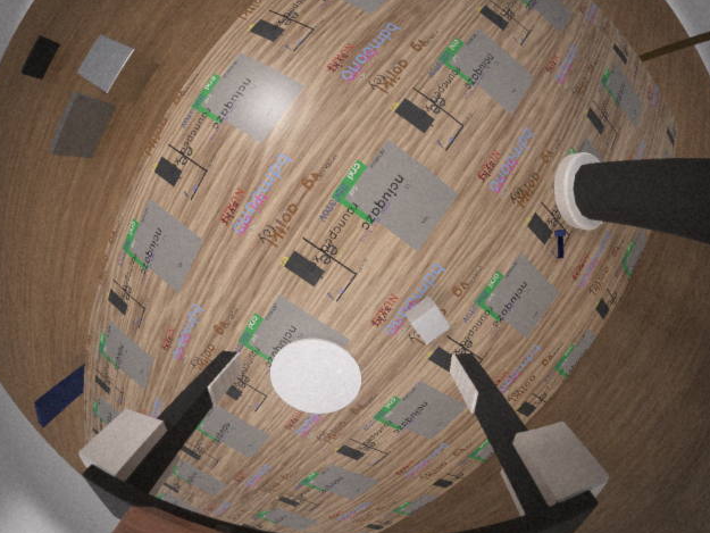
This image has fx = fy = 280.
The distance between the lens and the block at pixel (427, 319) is 9.8 inches.
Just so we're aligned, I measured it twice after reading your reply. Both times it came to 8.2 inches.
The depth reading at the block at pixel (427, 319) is 8.2 inches.
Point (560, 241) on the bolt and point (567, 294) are 2.5 inches apart.
